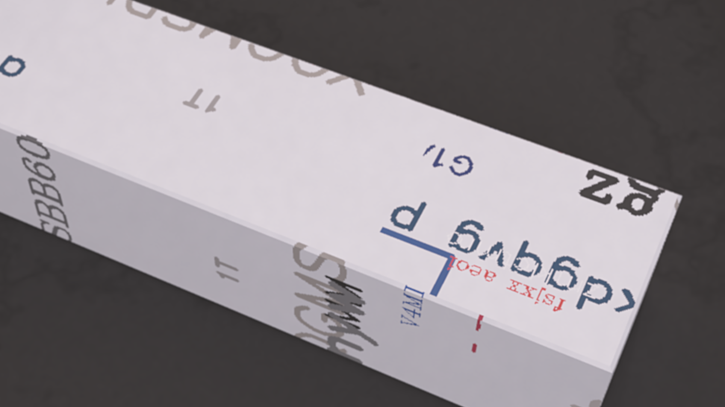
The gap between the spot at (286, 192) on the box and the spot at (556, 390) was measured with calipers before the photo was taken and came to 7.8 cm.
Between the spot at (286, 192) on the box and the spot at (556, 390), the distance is 7.8 cm.
